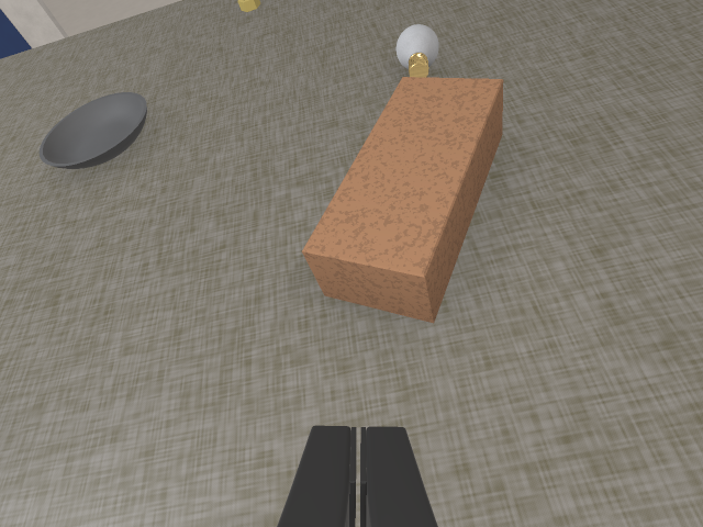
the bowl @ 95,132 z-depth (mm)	401
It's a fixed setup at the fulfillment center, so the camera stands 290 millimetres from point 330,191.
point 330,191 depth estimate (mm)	290
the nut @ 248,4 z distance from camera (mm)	484
